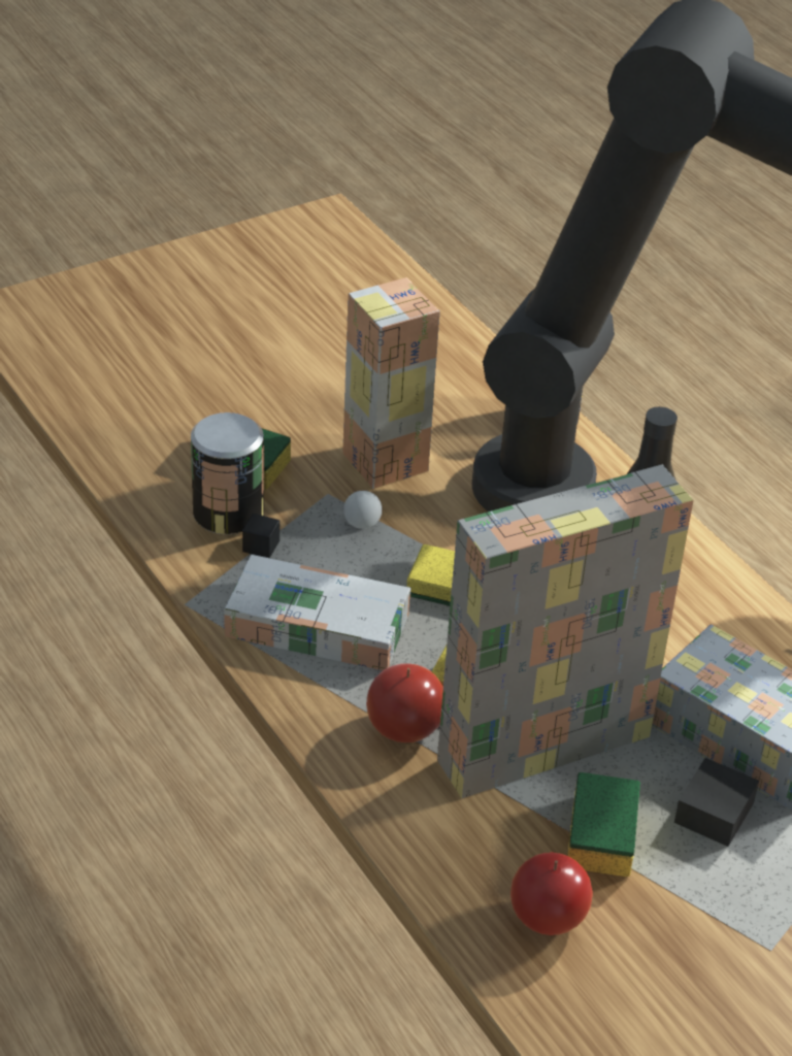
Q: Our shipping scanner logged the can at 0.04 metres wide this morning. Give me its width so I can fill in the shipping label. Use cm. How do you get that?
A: Actual span = 4.0 cm, as given
There's nothing to calculate: the width is 4.0 cm.
